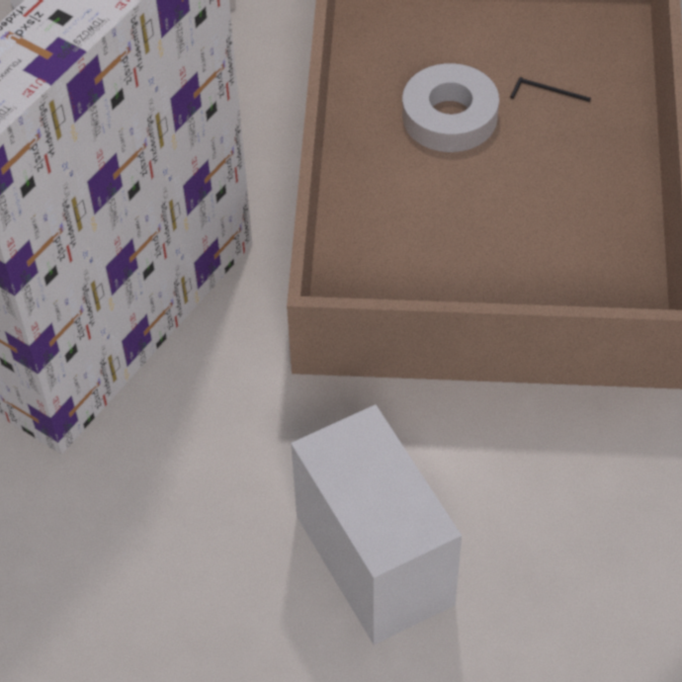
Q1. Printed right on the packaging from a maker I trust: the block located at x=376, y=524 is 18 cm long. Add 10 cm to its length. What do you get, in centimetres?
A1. 28 cm

